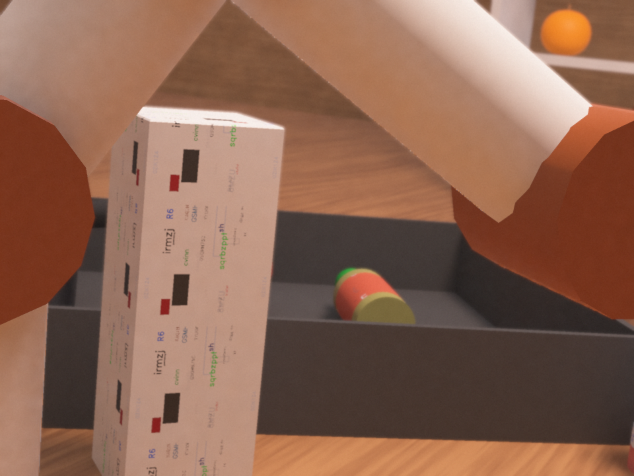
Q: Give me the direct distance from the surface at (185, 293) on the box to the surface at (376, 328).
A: approx 17 cm
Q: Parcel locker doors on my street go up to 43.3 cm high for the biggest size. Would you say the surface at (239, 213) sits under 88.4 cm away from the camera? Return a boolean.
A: true
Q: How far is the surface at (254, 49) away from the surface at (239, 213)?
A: It's about 297.4 cm.
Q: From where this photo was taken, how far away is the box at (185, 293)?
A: Close to 52.9 cm.
